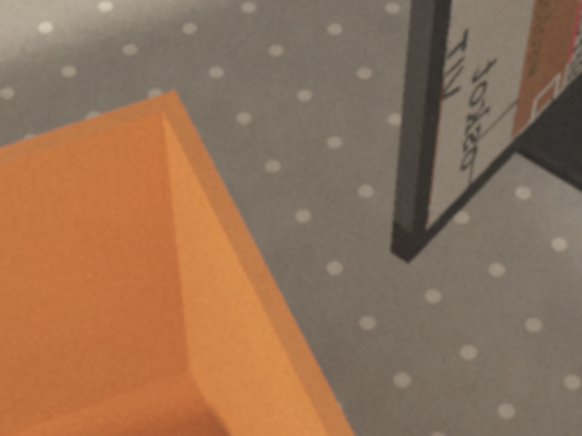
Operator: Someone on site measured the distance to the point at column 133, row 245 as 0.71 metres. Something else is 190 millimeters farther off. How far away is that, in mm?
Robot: 900 millimeters
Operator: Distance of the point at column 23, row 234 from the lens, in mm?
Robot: 672 millimeters
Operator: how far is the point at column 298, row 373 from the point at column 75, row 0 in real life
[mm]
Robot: 448 millimeters
